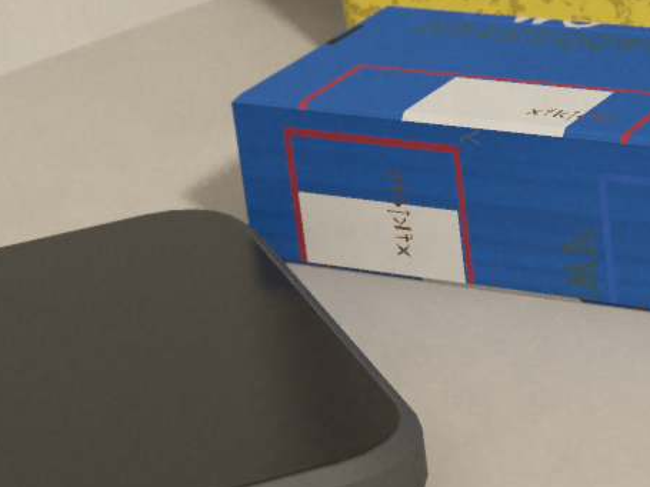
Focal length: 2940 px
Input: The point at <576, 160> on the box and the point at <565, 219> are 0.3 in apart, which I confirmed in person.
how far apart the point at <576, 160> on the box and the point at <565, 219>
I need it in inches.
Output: 0.3
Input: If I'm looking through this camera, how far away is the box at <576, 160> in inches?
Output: 12.8
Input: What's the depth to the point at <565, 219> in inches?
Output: 12.9
